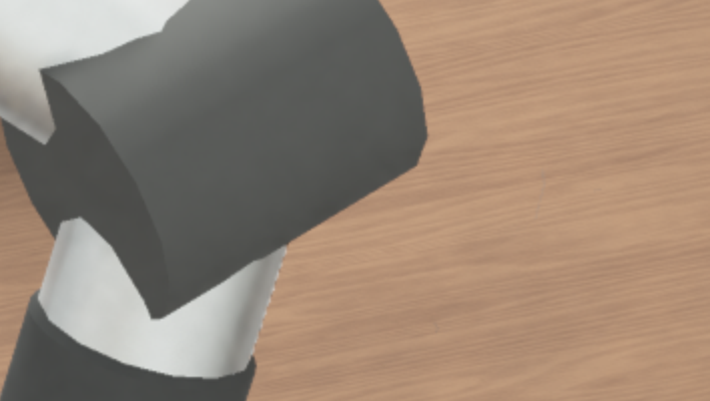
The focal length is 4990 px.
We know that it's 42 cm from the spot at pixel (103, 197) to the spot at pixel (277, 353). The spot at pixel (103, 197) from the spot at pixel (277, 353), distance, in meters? 0.42
